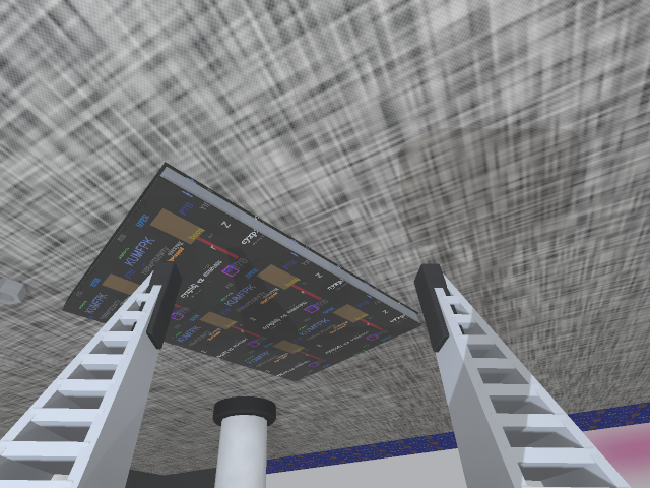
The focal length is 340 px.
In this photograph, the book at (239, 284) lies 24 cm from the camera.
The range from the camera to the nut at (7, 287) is 22.9 cm.
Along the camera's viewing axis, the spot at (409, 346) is 36.8 cm out.
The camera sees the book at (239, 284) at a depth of 24 cm.
